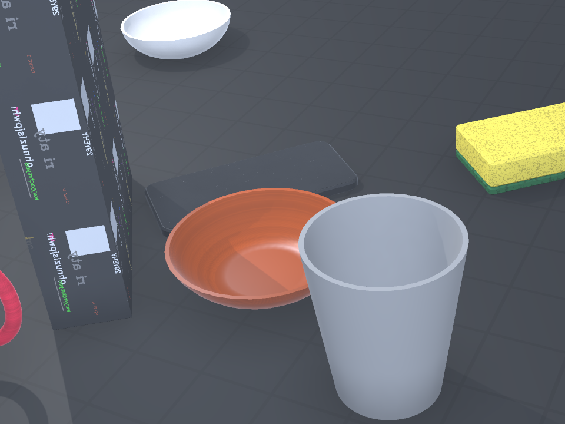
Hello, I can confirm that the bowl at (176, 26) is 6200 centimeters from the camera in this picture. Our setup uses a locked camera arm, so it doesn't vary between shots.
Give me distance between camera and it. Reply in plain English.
Roughly 102 centimeters. The 6200 centimeters figure must have the wrong number or unit.
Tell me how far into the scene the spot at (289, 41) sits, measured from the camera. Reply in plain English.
98.1 centimeters or so.
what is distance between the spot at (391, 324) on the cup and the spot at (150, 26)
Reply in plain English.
About 64.5 centimeters.
